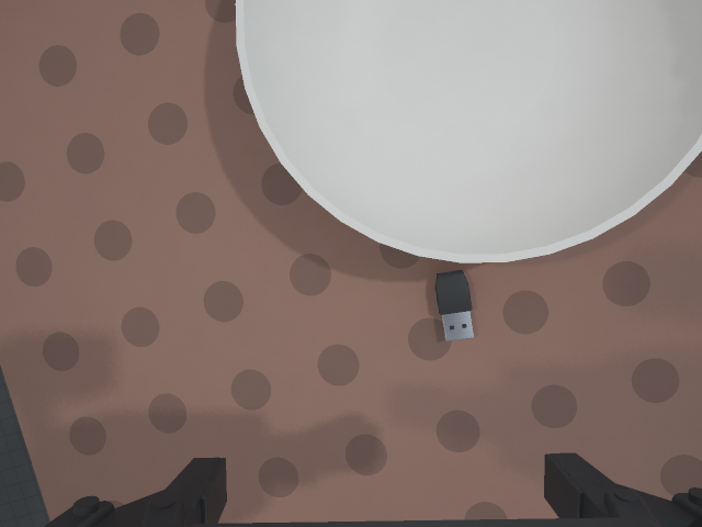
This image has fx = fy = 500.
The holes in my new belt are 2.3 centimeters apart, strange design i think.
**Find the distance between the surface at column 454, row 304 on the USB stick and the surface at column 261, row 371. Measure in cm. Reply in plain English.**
Roughly 9.4 centimeters in a straight line.

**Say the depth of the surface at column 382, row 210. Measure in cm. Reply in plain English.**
The depth is 19.3 centimeters.

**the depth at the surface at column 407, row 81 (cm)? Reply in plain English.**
21.4 centimeters, roughly.

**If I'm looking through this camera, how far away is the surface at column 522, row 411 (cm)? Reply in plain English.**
The camera is 22 centimeters from the surface at column 522, row 411.

